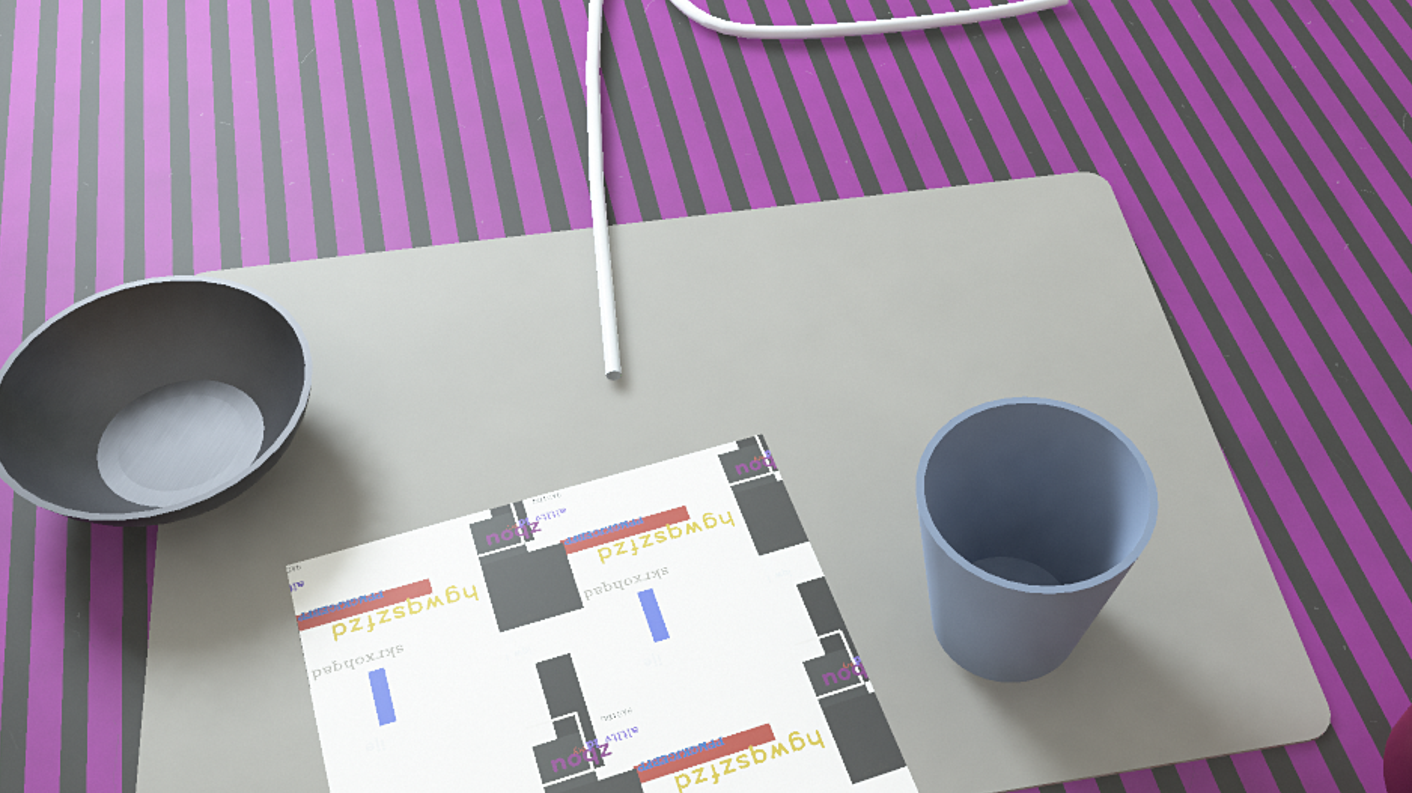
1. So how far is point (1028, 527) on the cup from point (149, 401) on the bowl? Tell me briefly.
About 0.393 m apart.
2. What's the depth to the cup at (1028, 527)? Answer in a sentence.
I'd estimate 0.571 m.
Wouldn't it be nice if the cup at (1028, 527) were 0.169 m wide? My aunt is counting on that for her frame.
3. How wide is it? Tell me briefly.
Just about 0.084 m.
